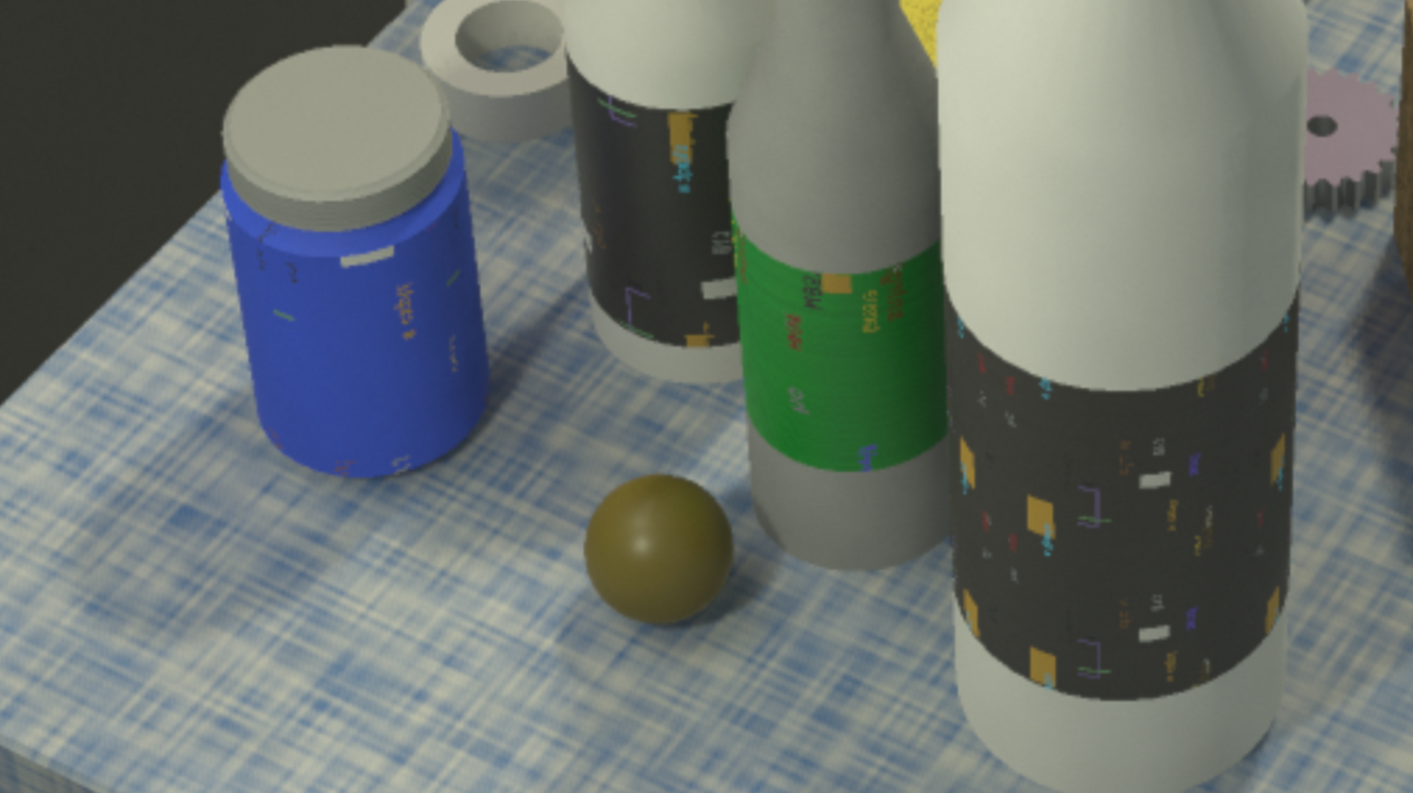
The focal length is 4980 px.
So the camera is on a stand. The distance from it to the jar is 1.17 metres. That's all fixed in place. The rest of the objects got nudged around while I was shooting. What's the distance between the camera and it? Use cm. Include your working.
Distance = 117.0 cm (from the question)
Answer: 117.0 cm
